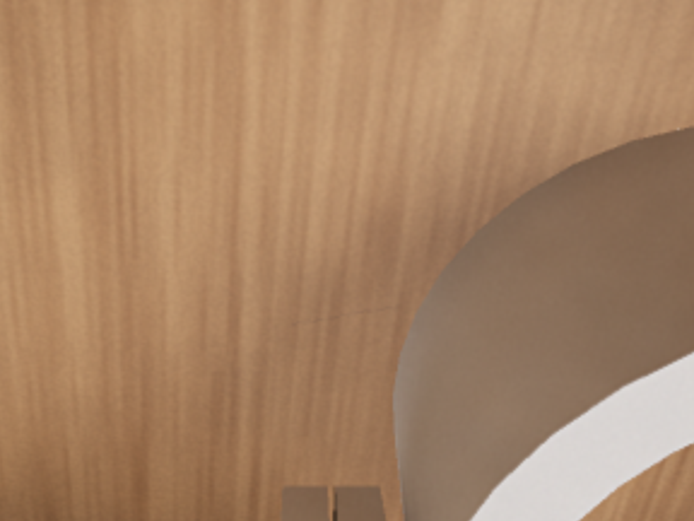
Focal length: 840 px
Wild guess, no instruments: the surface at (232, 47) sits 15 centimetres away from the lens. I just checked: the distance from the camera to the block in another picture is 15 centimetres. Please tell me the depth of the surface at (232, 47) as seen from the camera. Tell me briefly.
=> Measured from the camera, the surface at (232, 47) is 11.4 centimetres away.
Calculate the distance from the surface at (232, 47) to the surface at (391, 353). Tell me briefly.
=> The Euclidean distance from the surface at (232, 47) to the surface at (391, 353) measures 5.5 centimetres.
